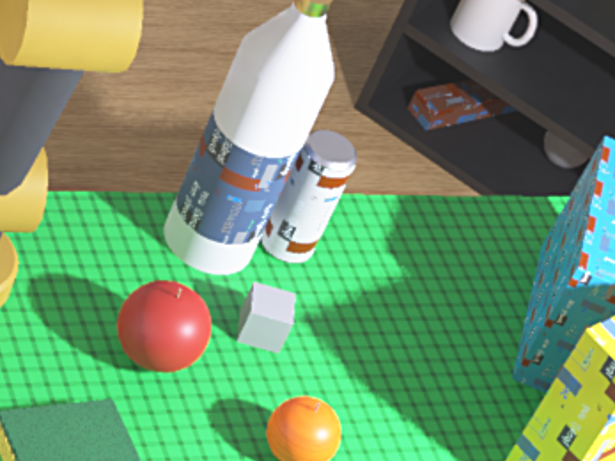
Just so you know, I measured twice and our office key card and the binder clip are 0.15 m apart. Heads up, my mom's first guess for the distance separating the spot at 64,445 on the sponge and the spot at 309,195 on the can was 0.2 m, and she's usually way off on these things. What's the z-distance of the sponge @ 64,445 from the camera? about 2 m
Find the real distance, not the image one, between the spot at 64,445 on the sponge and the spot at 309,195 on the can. about 0.4 m
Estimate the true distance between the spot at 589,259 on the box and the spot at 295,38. about 0.4 m
